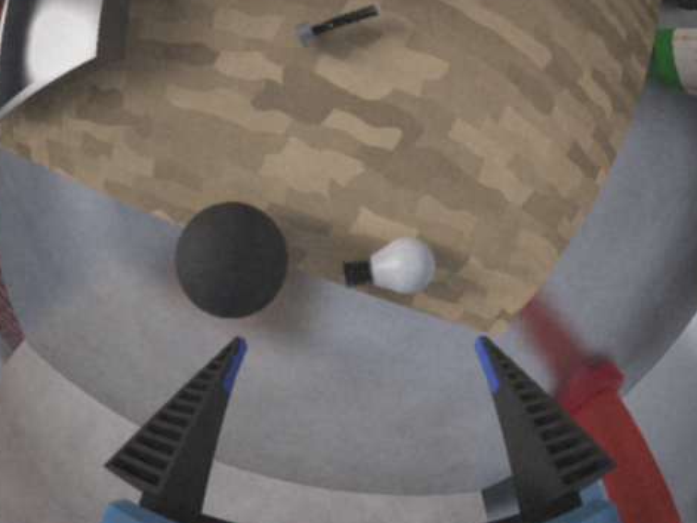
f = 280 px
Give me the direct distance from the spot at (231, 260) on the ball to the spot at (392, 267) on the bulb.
approx 5.6 cm
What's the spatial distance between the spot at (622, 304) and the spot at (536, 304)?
The distance is about 10.6 cm.
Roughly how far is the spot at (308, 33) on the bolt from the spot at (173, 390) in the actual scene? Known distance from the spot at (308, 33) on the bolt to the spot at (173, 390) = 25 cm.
The stated value is 25 cm.
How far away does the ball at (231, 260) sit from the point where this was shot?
7.7 cm from the camera.
